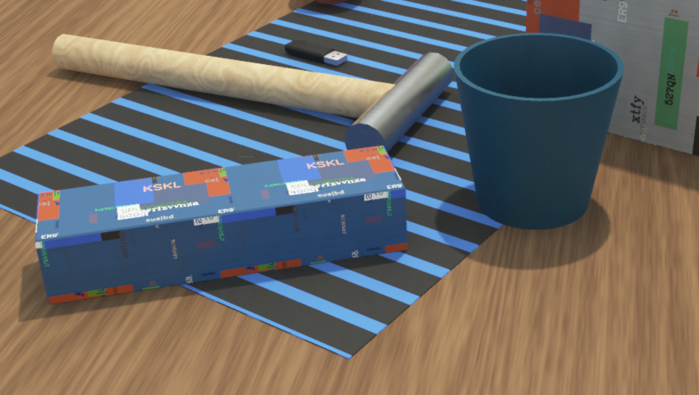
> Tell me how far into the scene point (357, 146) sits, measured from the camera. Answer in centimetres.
The depth is 66.7 cm.
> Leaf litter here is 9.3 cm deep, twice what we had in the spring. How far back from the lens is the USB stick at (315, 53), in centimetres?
Roughly 79.9 cm from the viewpoint.
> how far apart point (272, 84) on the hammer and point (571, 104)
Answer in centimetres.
About 24 cm, straight-line.
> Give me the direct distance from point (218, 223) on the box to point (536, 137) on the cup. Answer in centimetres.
Somewhere around 16.2 cm.
